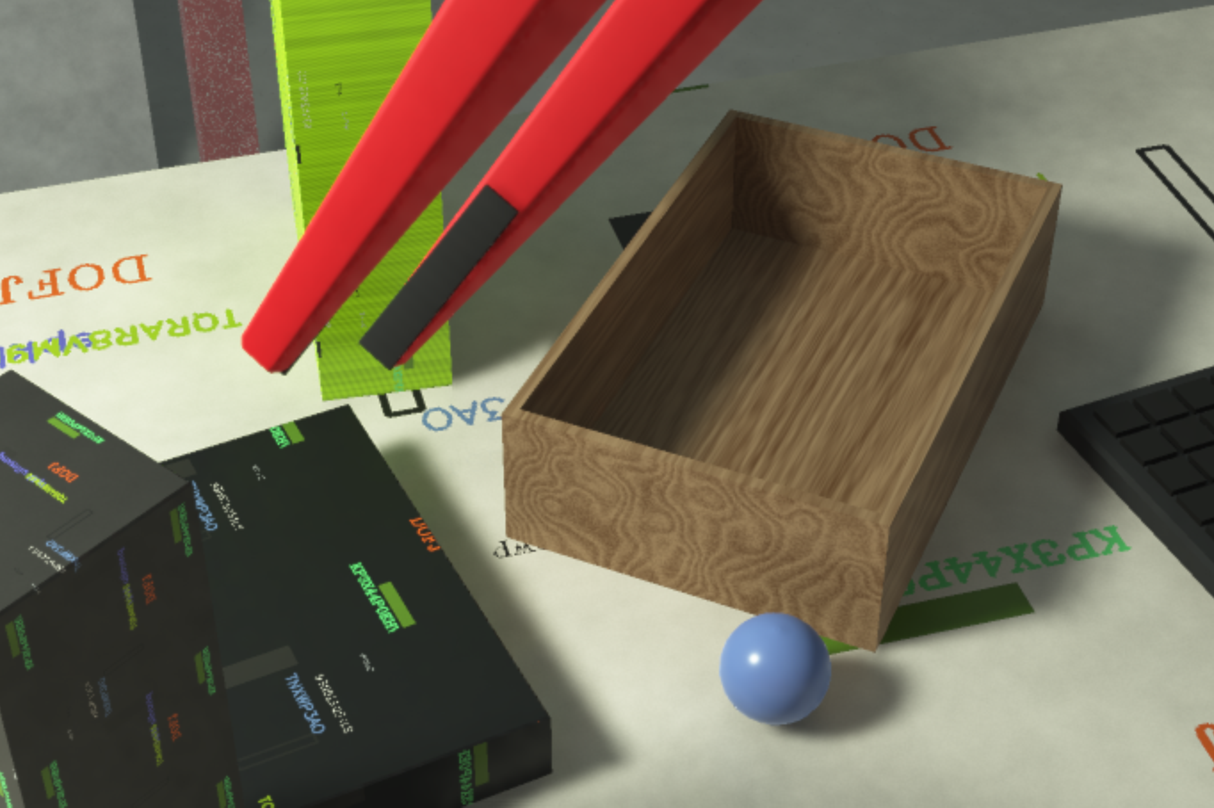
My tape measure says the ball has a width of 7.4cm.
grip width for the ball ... 7.4cm
